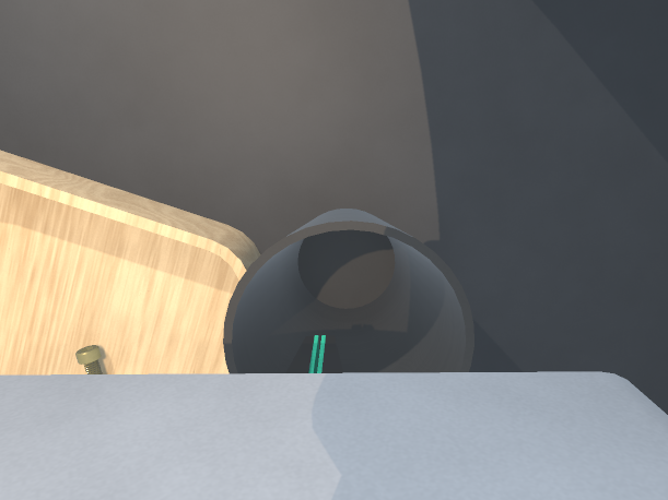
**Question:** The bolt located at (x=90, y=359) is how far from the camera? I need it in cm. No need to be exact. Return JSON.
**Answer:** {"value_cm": 28}

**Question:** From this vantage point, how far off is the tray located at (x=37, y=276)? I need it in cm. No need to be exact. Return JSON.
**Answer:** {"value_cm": 28}

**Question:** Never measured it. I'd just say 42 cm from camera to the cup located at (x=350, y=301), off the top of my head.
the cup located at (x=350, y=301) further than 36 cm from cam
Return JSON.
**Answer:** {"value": false}

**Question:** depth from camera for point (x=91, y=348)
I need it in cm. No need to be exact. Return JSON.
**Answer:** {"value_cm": 29}

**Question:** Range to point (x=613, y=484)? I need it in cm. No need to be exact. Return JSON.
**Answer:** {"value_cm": 6}

